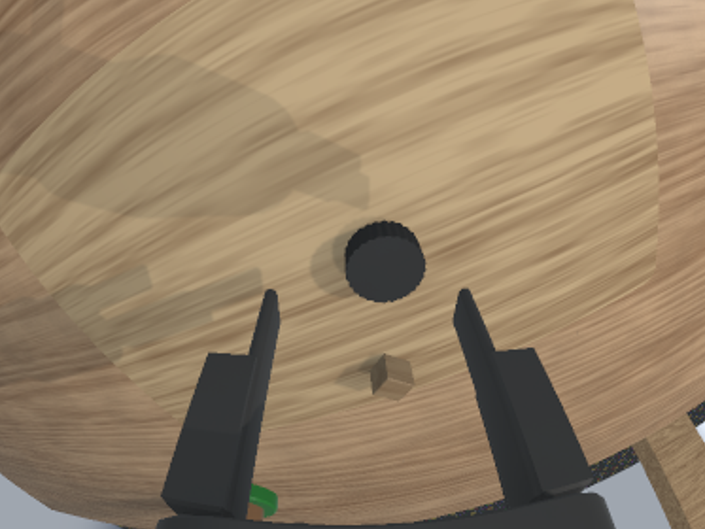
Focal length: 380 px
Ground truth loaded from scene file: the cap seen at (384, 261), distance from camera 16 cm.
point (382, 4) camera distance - 11 cm
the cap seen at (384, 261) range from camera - 16 cm
